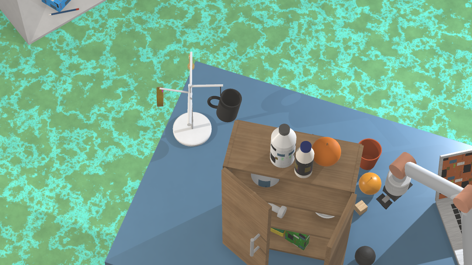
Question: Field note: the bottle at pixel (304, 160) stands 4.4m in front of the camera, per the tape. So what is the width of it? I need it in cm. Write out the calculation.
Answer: Depth ≈ 440.0 cm, as given
Endpoints: (295, 158), (313, 160)
Size in pixels = √((313 - 295)² + (160 - 158)²) = 18 px
Focal length ≈ 1200 px
Physical size = depth · size in pixels / focal length = 440.0 · 18 / 1200 = 6.6 cm
